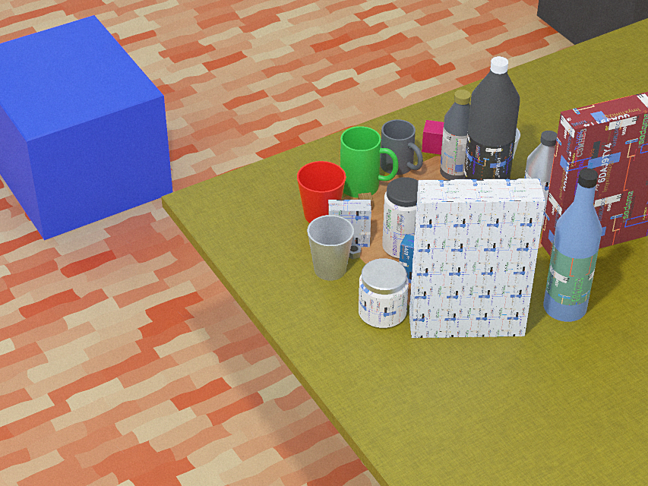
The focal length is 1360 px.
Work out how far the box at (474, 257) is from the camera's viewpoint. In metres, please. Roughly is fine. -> roughly 2.2m
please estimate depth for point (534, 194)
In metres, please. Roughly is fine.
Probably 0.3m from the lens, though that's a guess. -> roughly 2.1m
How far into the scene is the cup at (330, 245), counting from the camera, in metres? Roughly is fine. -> roughly 2.4m
